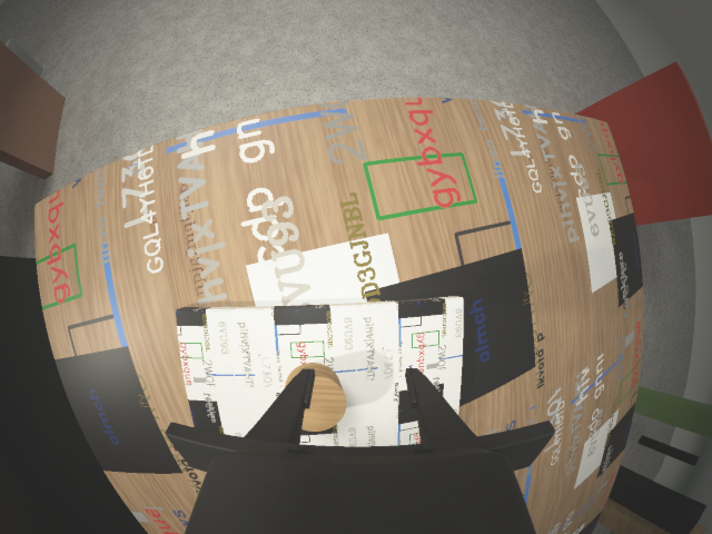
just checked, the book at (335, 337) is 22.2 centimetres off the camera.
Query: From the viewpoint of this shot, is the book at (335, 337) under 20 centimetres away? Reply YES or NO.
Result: NO
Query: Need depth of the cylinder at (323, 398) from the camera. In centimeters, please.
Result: approximately 18.8 centimetres
